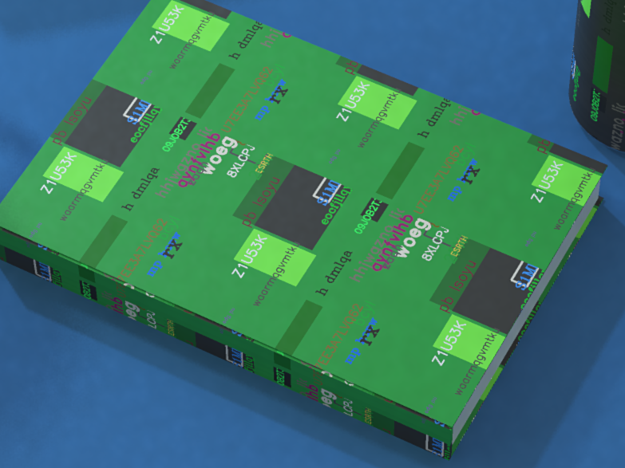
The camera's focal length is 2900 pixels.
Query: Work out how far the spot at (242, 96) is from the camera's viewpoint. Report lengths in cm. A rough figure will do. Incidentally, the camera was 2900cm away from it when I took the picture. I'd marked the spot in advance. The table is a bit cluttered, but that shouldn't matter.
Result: 2900cm can't be right. It looks like about 125cm.
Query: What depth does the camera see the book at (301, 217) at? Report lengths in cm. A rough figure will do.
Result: 121cm
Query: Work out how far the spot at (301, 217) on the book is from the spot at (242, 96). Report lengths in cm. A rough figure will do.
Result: 7cm
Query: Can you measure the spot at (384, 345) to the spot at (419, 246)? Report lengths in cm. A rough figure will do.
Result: 5cm
